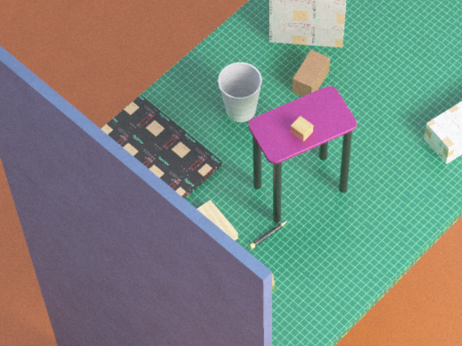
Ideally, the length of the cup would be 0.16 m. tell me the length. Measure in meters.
roughly 0.12 m

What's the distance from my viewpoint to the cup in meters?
roughly 3.17 m

